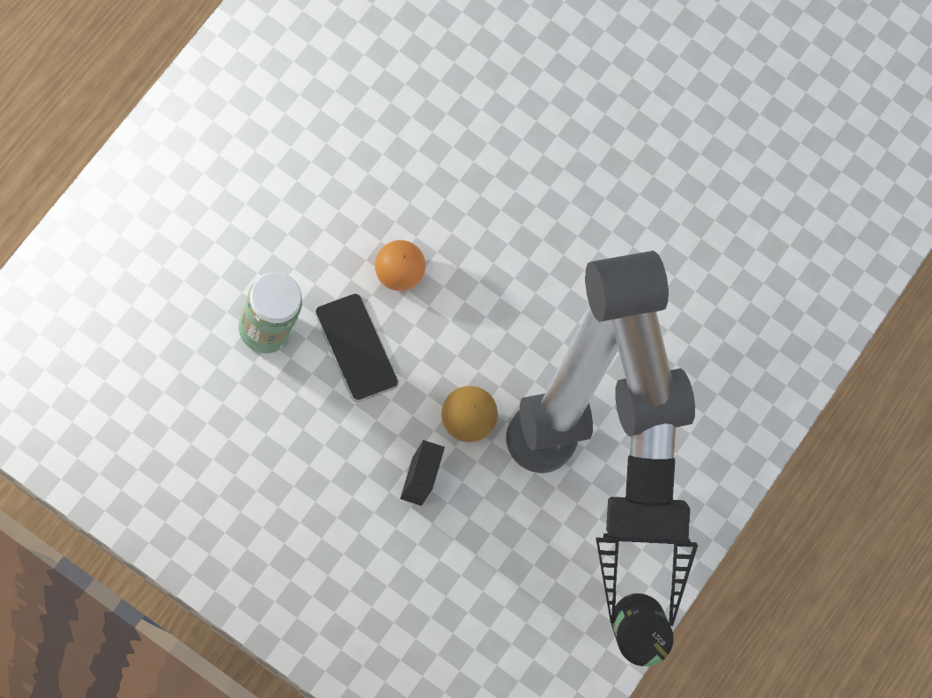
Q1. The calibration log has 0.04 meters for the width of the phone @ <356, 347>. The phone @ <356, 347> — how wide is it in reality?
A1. 0.04 meters.

